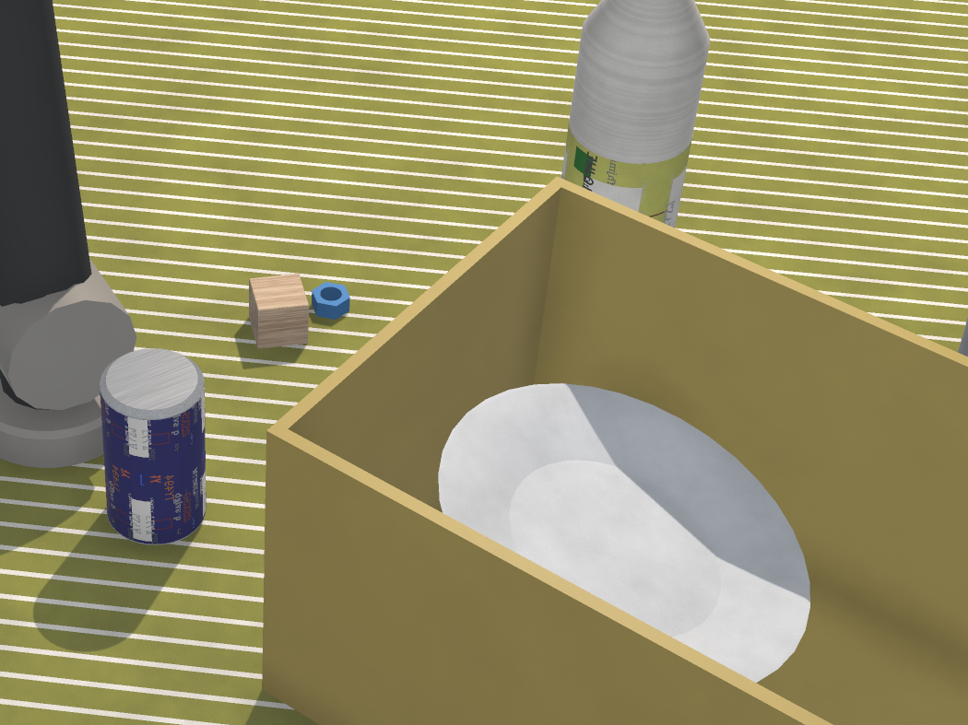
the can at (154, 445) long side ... 5.2 inches.
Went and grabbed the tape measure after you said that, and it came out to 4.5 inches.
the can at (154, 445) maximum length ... 4.5 inches.
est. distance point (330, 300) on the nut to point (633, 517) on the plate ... 12.8 inches.
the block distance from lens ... 48.5 inches.
